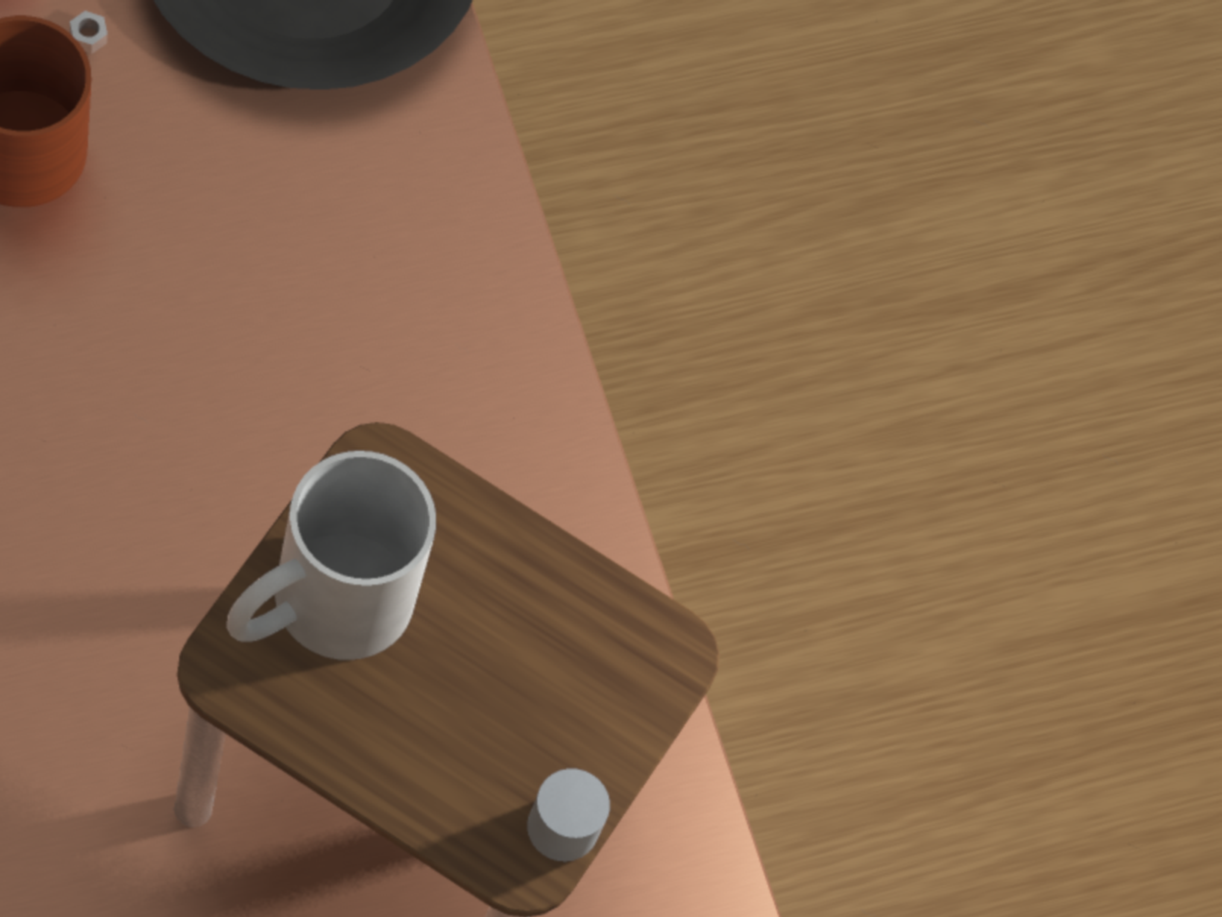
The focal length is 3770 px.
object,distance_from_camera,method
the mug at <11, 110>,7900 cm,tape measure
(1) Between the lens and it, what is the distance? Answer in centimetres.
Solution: 7900 cm can't be right. It looks like about 209 cm.
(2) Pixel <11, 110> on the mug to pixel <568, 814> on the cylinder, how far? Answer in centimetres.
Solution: 59 cm.
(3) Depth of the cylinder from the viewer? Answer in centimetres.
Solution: 173 cm.
